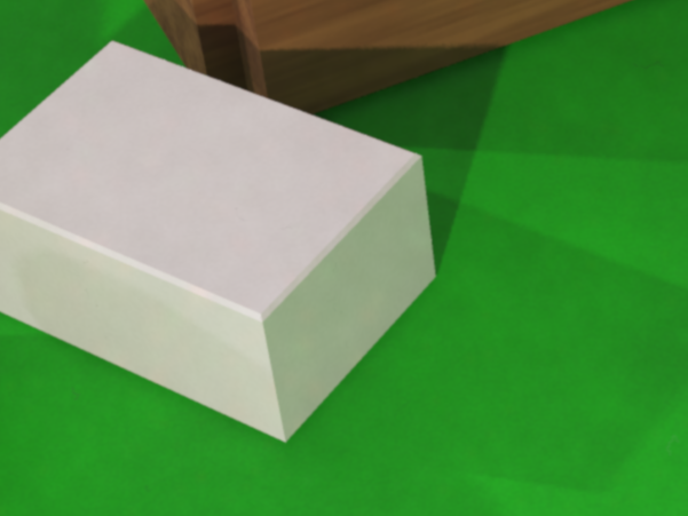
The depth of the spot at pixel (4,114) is 47 centimeters.
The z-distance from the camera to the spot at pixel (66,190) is 40.2 centimeters.
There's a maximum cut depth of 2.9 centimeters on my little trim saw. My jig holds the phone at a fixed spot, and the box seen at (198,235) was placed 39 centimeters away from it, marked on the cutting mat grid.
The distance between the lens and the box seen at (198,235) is 39 centimeters.
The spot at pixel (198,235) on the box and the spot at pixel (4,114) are 9.5 centimeters apart.
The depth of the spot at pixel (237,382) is 39.1 centimeters.
